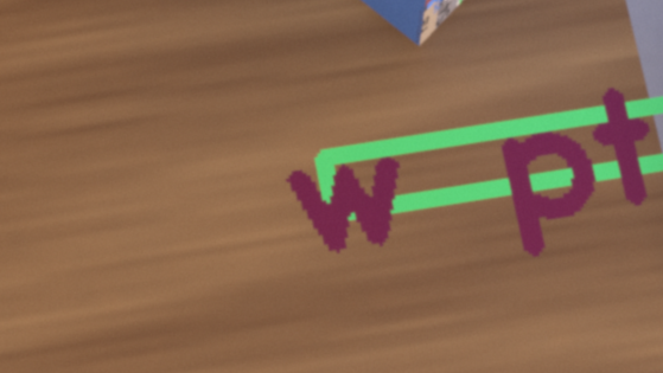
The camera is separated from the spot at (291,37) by 50.2 centimeters.
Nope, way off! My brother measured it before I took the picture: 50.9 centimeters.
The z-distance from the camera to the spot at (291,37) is 50.9 centimeters.
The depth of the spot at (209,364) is 48.9 centimeters.
